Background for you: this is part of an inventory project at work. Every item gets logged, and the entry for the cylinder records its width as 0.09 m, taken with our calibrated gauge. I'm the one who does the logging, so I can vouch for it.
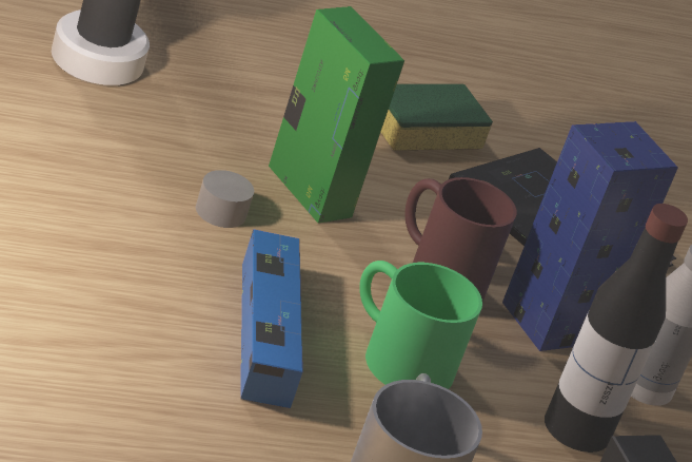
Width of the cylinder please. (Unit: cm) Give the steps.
Physical size ~ 9.0 cm (your figure)
Answer: 9.0 cm
